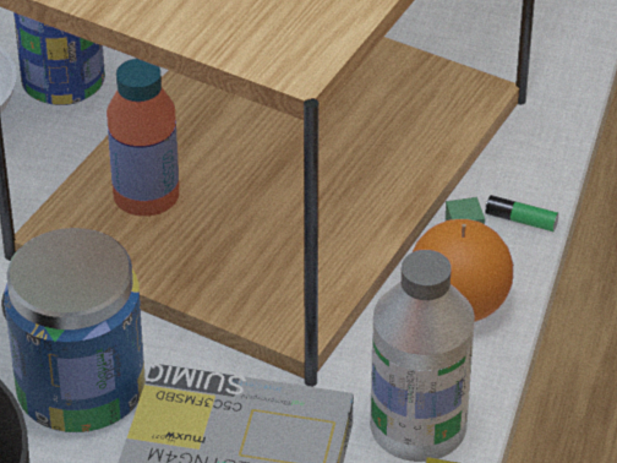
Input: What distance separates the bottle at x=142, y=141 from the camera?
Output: 5 ft.
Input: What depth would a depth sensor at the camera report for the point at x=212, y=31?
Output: 4.4 ft.
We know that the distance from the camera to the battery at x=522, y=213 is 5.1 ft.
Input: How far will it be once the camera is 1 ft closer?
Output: 4.1 ft.
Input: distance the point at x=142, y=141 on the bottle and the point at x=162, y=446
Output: 0.7 ft.
